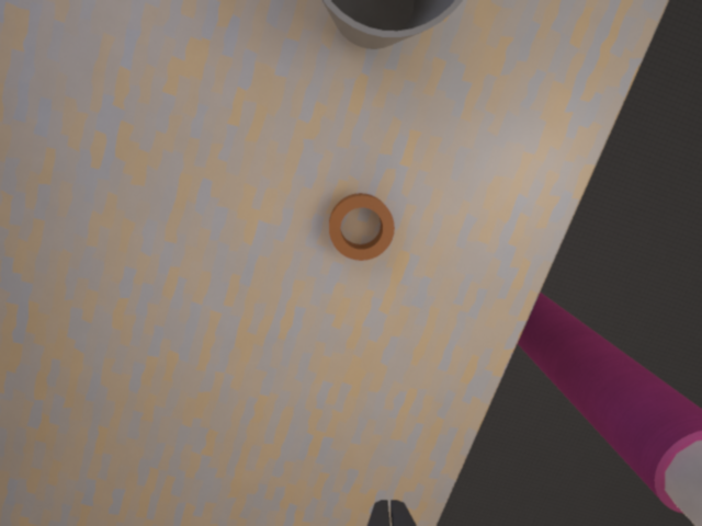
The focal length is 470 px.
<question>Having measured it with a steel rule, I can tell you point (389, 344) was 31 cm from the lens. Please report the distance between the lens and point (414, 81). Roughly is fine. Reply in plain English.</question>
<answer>27 cm from the camera.</answer>
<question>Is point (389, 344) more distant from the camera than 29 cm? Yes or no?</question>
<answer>Yes</answer>
